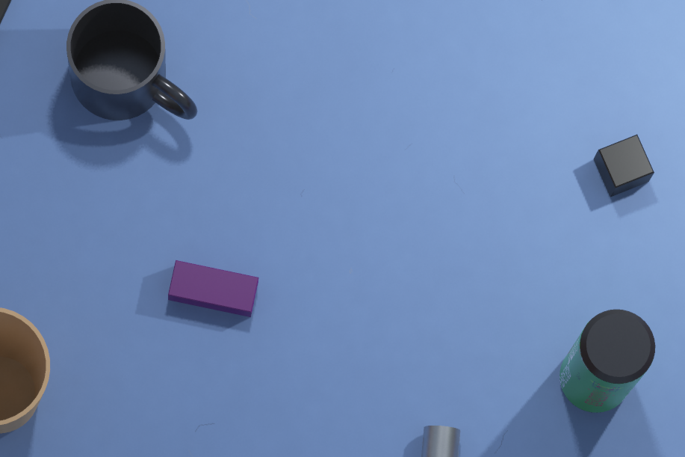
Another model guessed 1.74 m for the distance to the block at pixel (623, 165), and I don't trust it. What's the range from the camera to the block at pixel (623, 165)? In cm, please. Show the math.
True size ≈ 3.7 cm
Edges: (600, 174), (647, 156)
Apparent size = √((647 − 600)² + (174 − 156)²) = 50 px
Focal length ≈ 3200 px
Depth = focal length × true size / apparent size = 3200 × 3.7 / 50 = 236.8 cm
